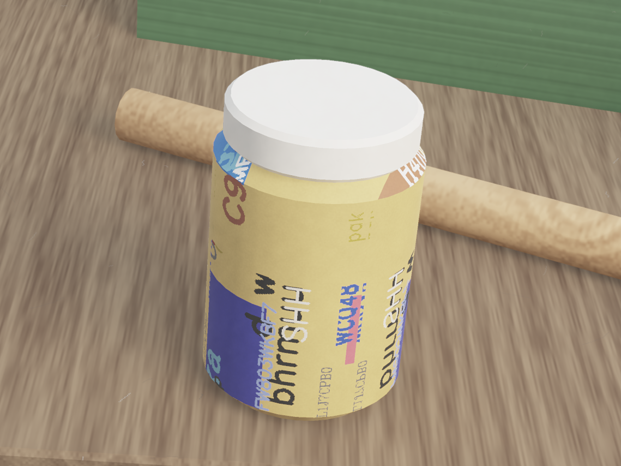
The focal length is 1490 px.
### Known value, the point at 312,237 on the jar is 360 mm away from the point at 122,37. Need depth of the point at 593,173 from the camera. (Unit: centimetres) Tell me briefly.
That's 71.2 cm.

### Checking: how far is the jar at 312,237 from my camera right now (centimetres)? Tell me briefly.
The depth is 48.1 cm.

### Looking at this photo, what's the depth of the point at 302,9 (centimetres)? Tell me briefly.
The camera is 78.3 cm from the point at 302,9.

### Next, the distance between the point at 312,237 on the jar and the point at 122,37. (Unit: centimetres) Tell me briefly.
36 cm, going by the figure you gave.

